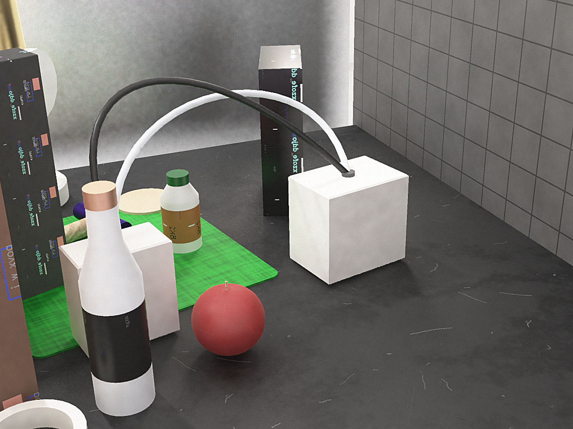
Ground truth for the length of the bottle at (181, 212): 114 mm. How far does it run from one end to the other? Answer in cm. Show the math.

Physical span = 11.4 cm (your figure)
There's nothing to calculate: the length is 11.4 cm.
